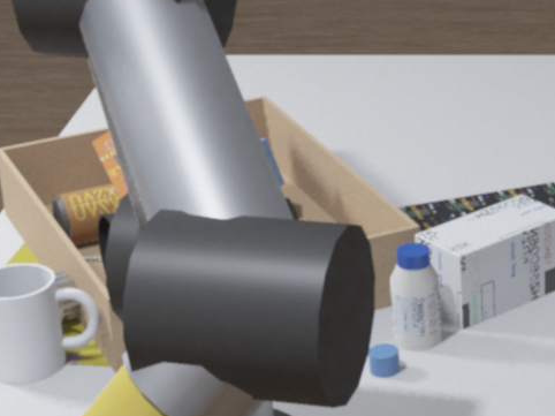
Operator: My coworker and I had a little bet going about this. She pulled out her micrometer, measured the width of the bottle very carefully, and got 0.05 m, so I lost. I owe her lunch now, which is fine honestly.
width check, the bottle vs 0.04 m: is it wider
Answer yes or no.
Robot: Yes.
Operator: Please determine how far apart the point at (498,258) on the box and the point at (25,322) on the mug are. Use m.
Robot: ~0.51 m.
